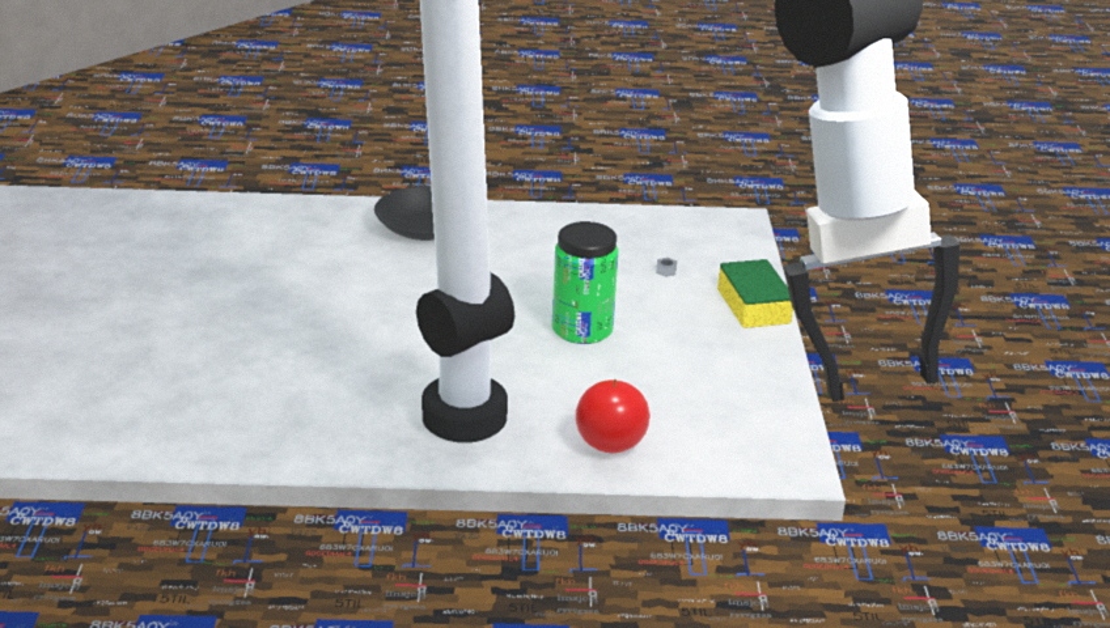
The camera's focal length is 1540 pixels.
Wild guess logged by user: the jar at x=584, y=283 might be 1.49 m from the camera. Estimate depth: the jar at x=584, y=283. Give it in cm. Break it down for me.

True size: about 14.3 cm
Edge pixels: (581, 343), (588, 222)
Size in the image = sqrt((588 - 581)^2 + (343 - 222)^2) = 121 px
Distance from the camera = focal length * true size / size in the image = 1540 * 14.3 / 121 = 182.0 cm
